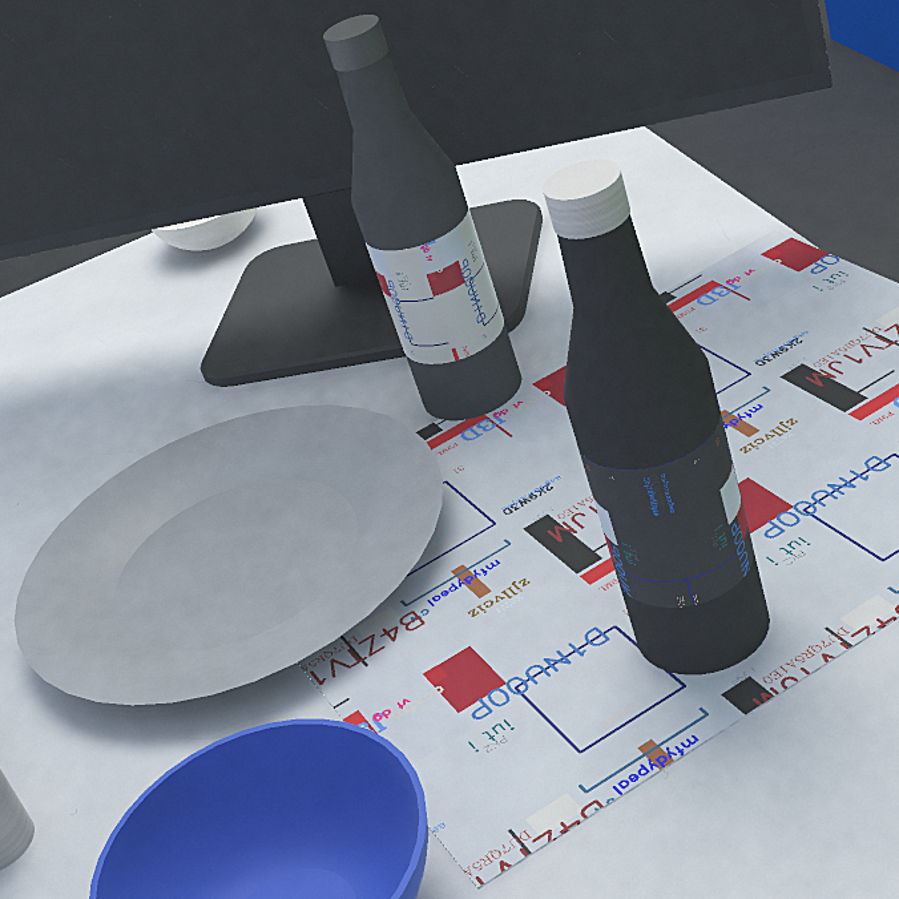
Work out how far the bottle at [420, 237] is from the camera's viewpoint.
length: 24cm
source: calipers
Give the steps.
True size ≈ 24.0 cm, as given
Endpoints: (348, 18), (480, 416)
Size in pixels = √((480 − 348)² + (416 − 18)²) = 419 px
Focal length ≈ 1630 px
Distance from the camera = focal length × true size / size in pixels = 1630 × 24.0 / 419 = 93.4 cm
